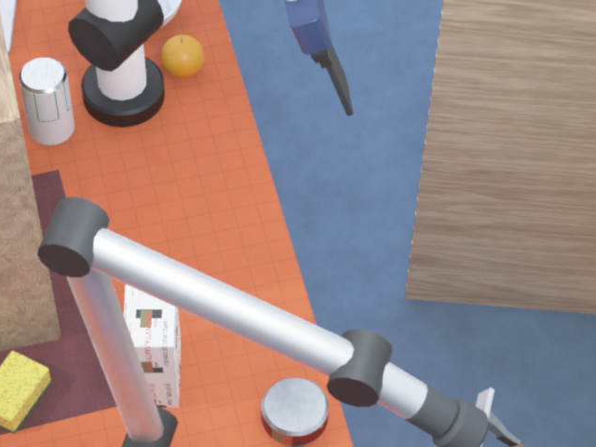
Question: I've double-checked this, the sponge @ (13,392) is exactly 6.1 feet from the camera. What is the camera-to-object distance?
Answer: Depth: 6.1 feet.

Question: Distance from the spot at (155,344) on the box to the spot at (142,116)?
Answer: I get 1.4 feet.

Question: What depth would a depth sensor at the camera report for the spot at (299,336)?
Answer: That's 4.8 feet.

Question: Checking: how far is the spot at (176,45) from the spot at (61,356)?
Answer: I get 1.5 feet.

